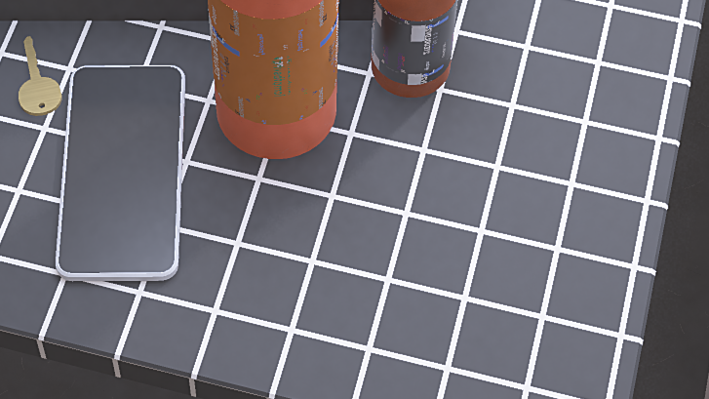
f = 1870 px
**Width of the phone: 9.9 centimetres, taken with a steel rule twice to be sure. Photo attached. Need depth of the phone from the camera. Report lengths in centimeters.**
155.5 centimetres from the camera.

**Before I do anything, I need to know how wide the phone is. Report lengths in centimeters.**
9.9 centimetres wide.

